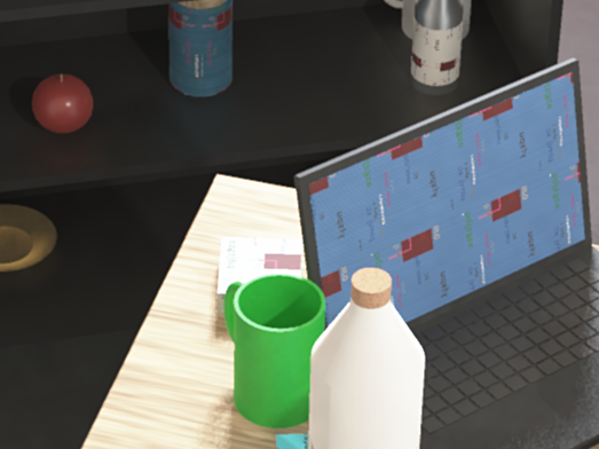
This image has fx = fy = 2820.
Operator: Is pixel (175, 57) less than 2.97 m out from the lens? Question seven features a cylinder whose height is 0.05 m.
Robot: No
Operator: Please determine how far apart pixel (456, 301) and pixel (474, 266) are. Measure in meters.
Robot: 0.04 m
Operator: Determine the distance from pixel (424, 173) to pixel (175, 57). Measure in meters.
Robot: 1.11 m
